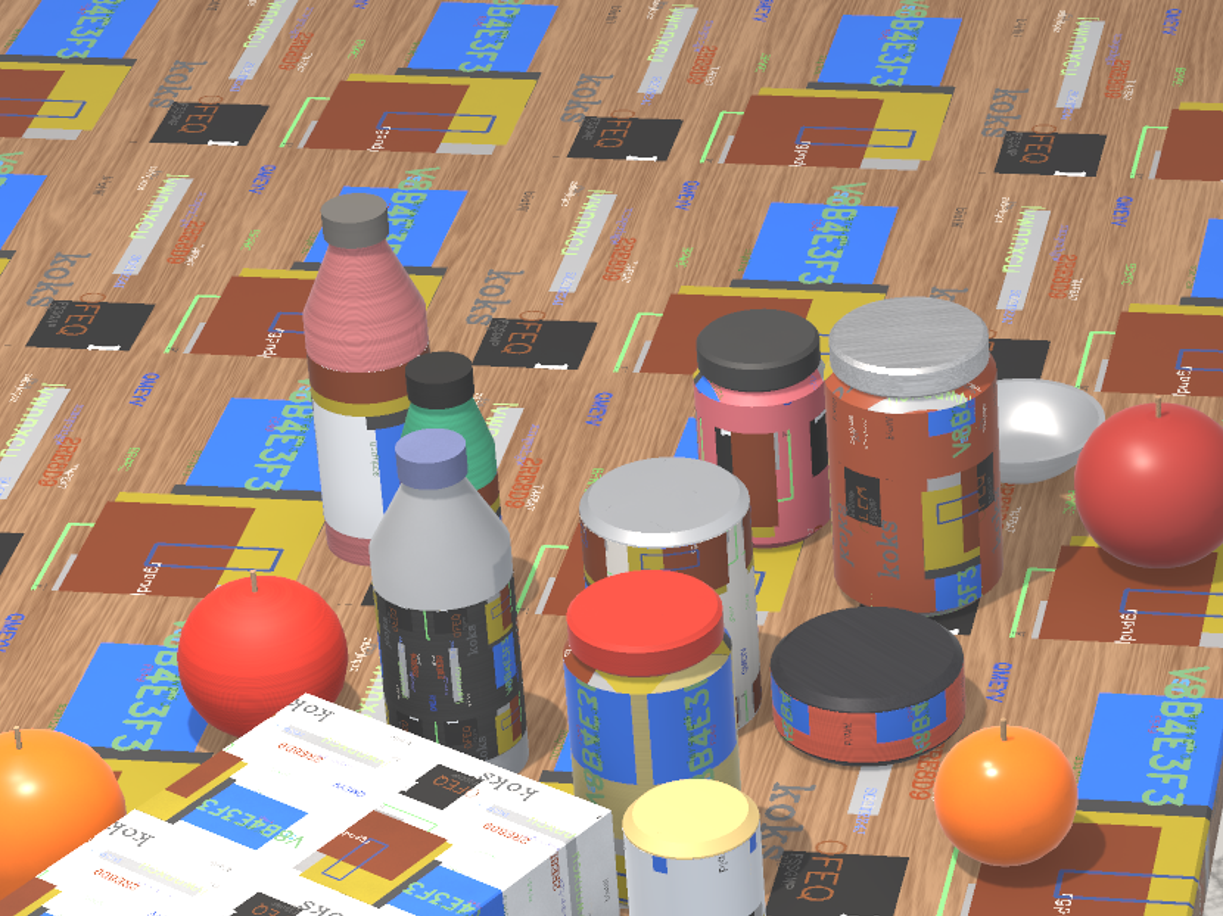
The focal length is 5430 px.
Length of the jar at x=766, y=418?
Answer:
0.11 meters.
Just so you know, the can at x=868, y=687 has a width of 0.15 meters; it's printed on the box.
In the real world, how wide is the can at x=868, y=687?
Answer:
0.15 meters.
